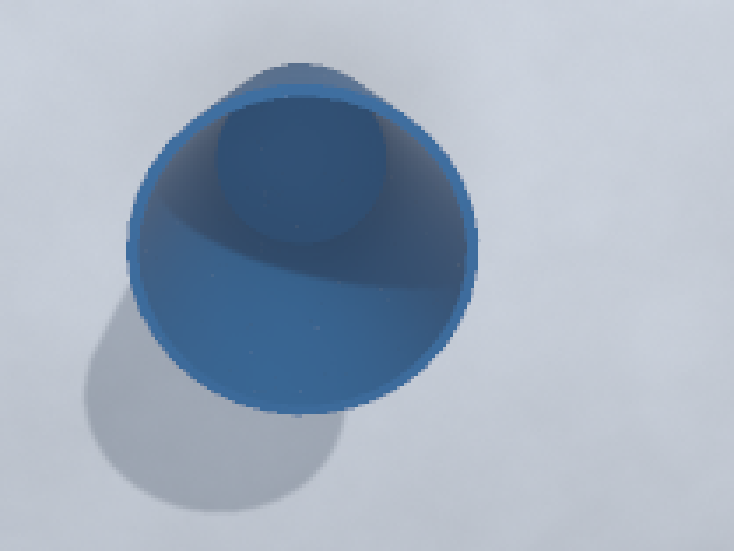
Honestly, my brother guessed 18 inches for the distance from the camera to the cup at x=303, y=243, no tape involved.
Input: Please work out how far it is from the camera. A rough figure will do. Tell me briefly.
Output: The range from the camera to the cup at x=303, y=243 is 14 inches.
